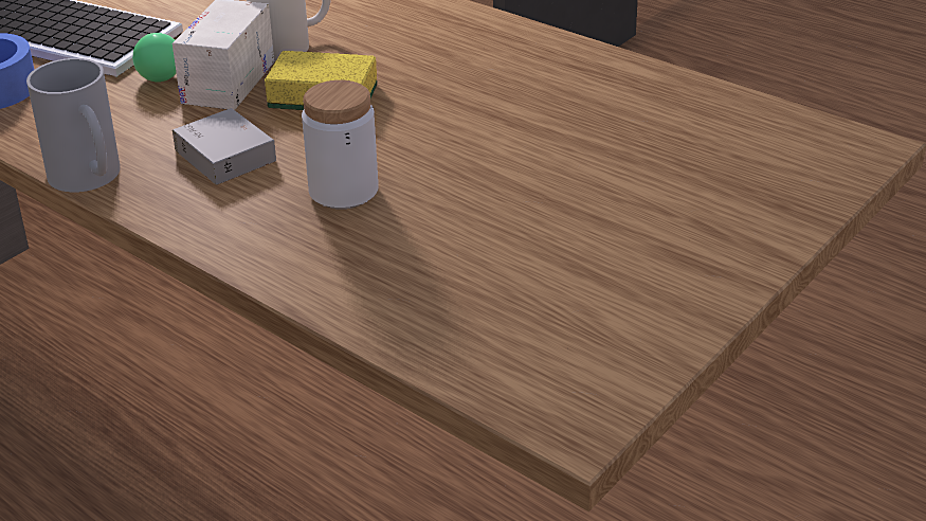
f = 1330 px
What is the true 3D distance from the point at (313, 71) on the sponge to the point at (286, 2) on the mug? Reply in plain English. A straight line from the point at (313, 71) on the sponge to the point at (286, 2) on the mug would be 0.12 meters long.
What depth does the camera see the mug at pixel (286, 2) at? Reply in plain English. The mug at pixel (286, 2) is at a depth of 1.55 meters.
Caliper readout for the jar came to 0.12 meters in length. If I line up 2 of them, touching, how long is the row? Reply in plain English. That comes to 0.24 meters.
